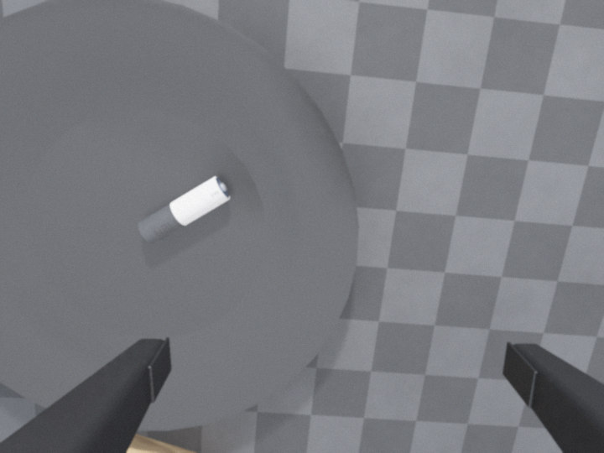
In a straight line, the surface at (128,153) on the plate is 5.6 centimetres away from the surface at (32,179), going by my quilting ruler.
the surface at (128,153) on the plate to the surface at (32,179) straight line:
5.6 centimetres.
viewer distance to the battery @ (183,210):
22.4 centimetres.
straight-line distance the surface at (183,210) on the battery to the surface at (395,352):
16 centimetres.
